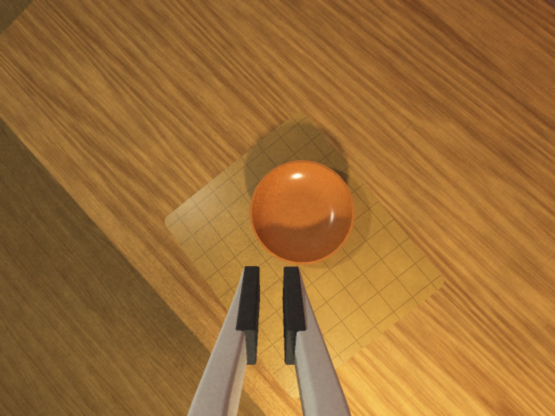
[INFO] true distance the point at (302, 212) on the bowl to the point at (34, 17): 52.8 cm
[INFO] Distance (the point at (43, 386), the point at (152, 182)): 141.2 cm
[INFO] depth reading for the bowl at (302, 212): 34.7 cm
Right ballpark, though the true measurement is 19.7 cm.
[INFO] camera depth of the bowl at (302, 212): 19.7 cm
